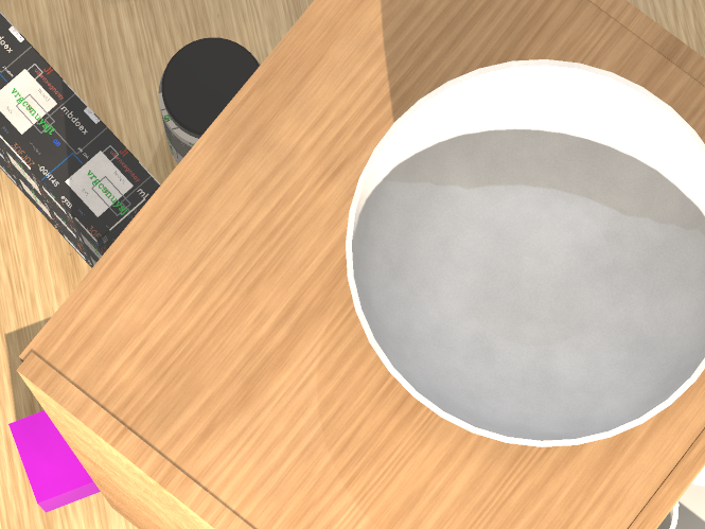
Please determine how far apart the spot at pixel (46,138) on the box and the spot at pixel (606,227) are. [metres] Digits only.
0.56
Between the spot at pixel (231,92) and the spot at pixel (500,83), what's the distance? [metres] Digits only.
0.57
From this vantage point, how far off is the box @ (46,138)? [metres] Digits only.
1.72
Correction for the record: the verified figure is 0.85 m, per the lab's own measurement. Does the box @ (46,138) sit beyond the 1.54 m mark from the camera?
no
